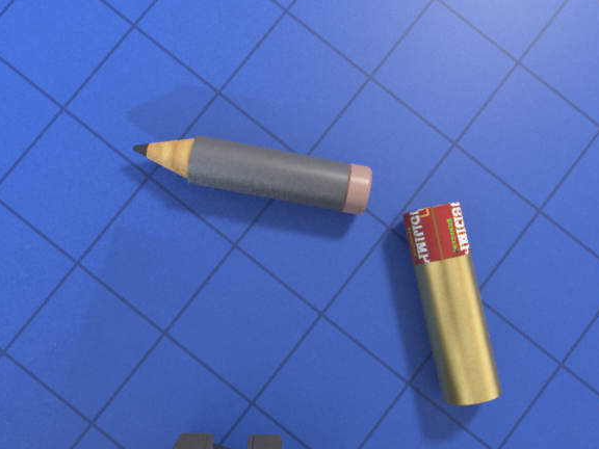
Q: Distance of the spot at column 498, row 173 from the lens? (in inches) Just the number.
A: 9.6
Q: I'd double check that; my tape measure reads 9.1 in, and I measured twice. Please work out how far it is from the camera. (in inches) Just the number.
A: 9.1
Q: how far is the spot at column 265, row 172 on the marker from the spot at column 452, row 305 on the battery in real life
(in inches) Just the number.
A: 3
